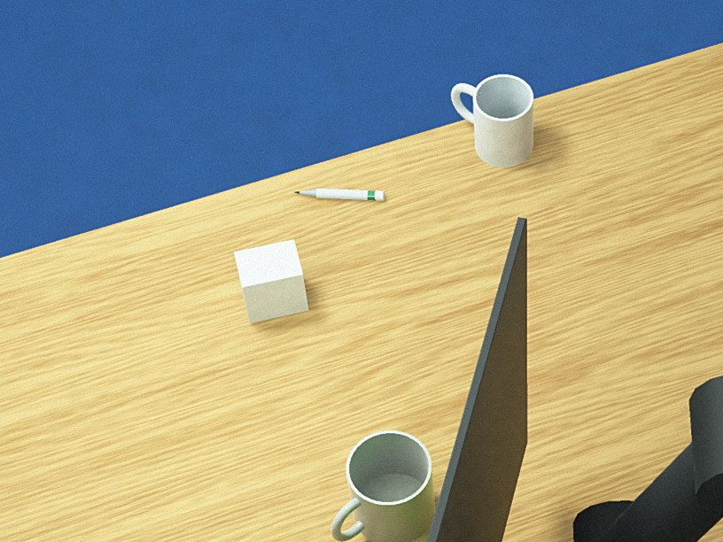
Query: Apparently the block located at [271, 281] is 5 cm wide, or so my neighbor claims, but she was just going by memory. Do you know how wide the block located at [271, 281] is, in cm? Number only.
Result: 7
